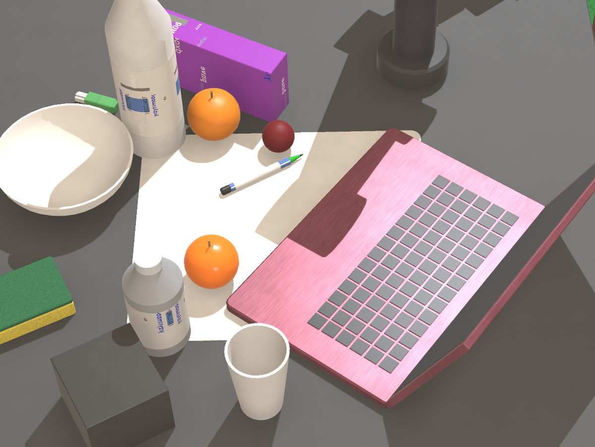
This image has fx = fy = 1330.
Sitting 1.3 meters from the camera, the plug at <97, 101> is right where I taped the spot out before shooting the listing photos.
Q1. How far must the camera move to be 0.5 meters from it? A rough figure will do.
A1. 0.8 meters

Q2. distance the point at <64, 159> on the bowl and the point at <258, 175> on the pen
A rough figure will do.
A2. Approximately 0.2 meters

